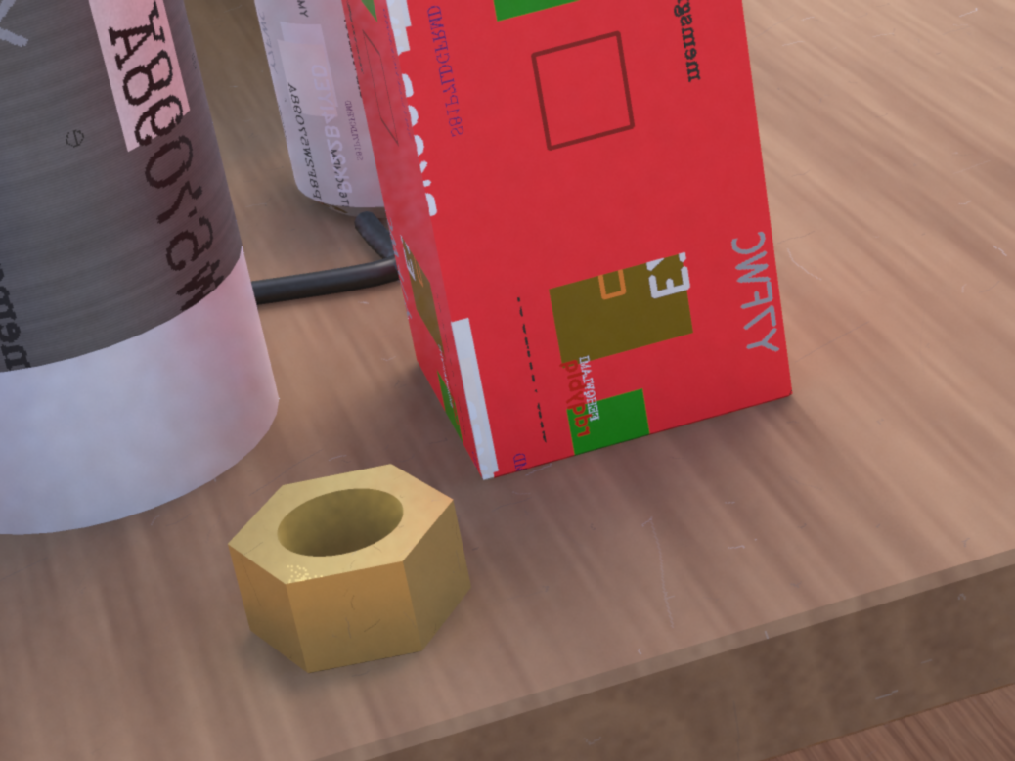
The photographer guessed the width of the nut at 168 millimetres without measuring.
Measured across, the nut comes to 44 millimetres.
